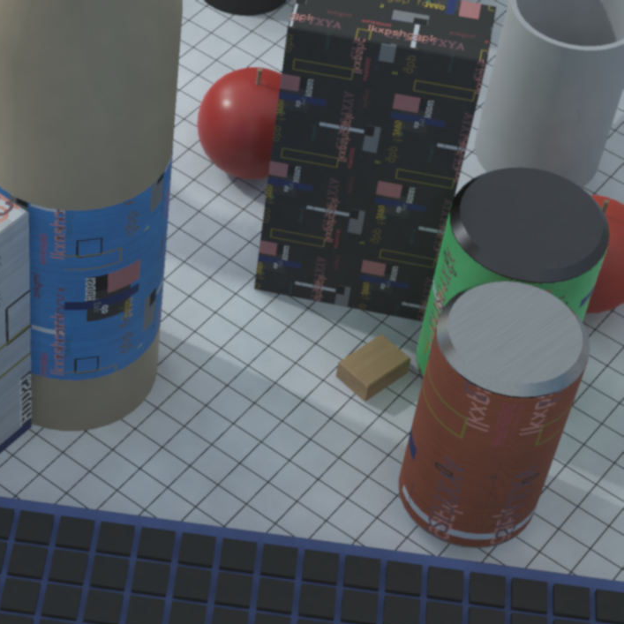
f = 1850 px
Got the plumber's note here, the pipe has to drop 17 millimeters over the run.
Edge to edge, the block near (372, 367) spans 33 millimeters.
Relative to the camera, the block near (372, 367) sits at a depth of 925 millimeters.
